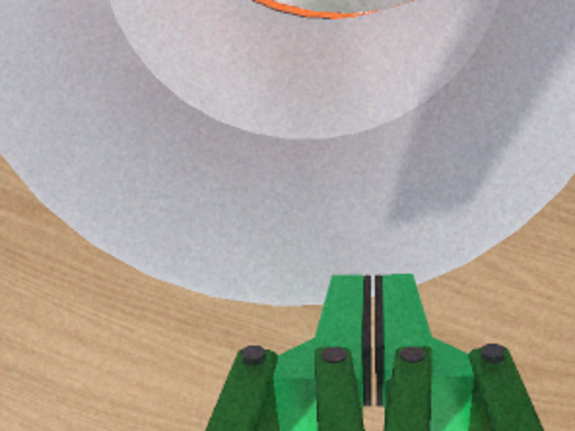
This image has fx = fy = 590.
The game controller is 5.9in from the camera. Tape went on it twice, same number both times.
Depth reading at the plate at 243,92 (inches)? ~6in.
